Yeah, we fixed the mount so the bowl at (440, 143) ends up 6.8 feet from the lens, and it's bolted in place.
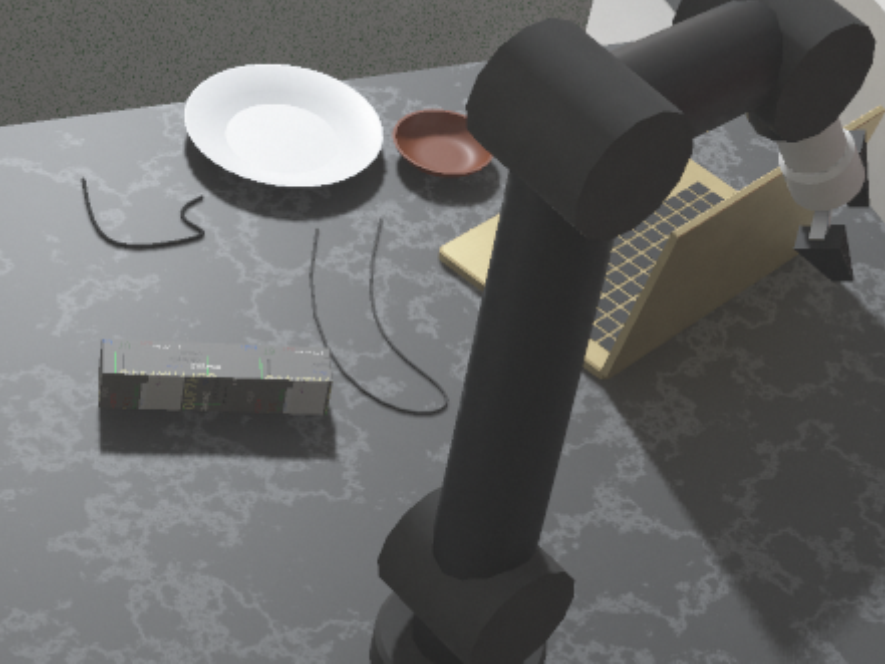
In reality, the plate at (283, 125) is 0.5 feet wide.
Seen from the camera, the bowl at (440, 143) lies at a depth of 6.8 feet.
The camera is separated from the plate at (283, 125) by 6.7 feet.
